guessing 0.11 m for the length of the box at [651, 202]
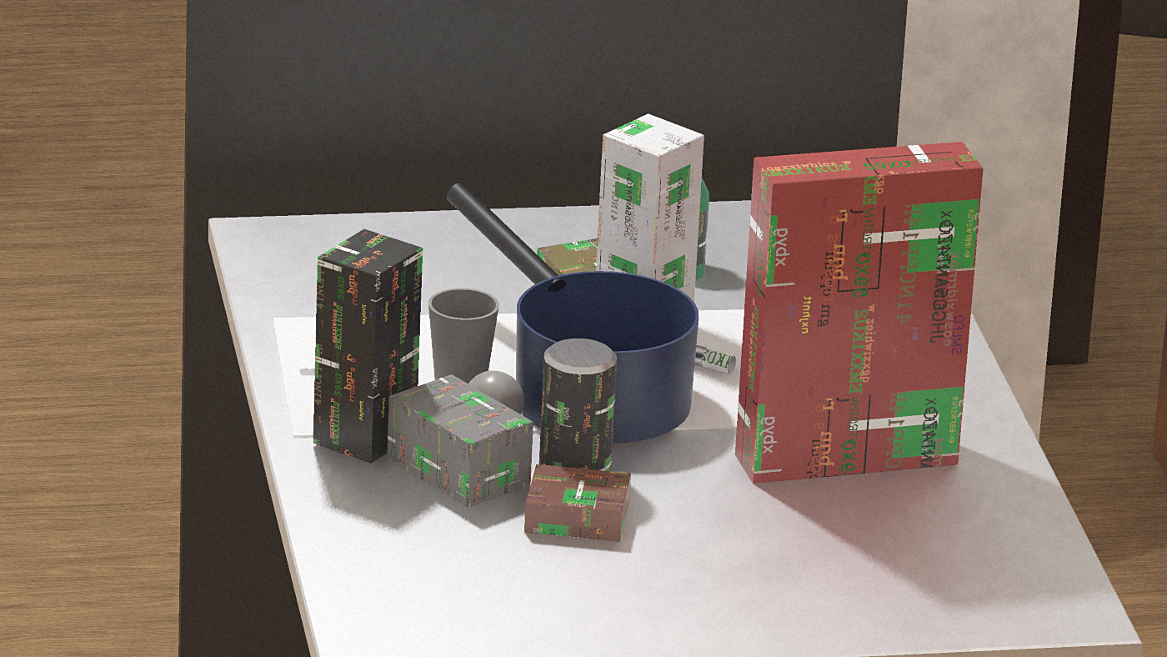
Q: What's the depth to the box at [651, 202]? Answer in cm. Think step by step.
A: Physical size ≈ 15.2 cm
Endpoints: (645, 275), (654, 116)
Size in pixels = √((654 − 645)² + (275 − 116)²) = 159 px
Focal length ≈ 5440 px
Distance = focal length × physical size ÷ size in pixels = 5440 × 15.2 ÷ 159 = 520.1 cm
